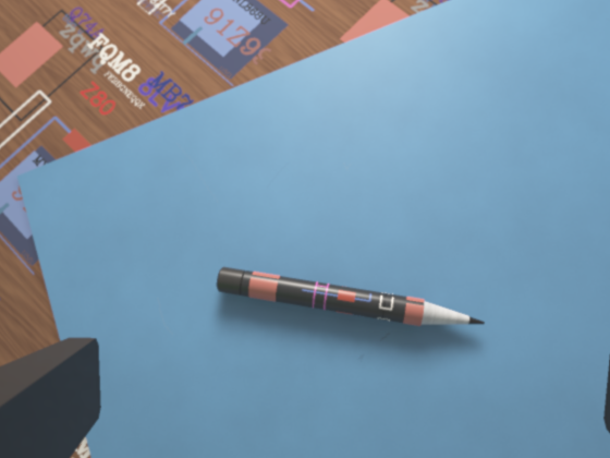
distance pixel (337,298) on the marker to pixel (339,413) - 56 mm
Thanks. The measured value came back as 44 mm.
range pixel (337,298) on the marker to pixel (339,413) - 44 mm
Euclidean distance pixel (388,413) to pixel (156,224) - 123 mm
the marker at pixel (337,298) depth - 209 mm
